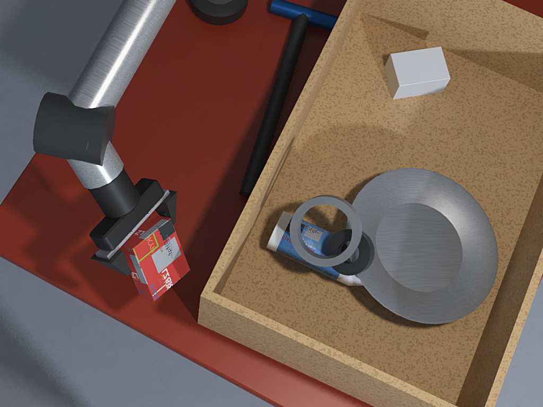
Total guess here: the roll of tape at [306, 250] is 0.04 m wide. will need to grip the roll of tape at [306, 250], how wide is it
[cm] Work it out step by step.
Depth ~ 130.4 cm
Edge pixels: (300, 256), (351, 205)
Apparent size = sqrt((351 - 300)**2 + (256 - 205)**2) = 72 px
Focal length ~ 950 px
Actual size = depth * apparent size / focal length = 130.4 * 72 / 950 = 9.9 cm
